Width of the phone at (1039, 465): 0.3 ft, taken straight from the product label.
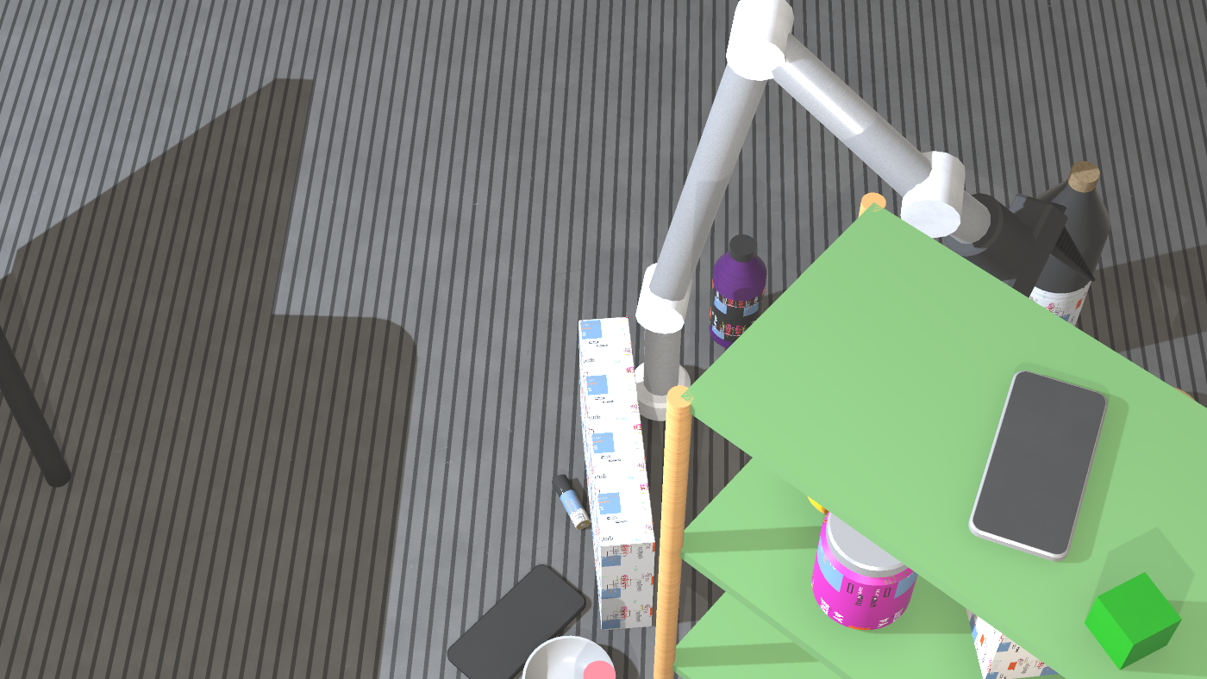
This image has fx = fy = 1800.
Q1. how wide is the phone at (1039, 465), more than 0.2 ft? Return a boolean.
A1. True

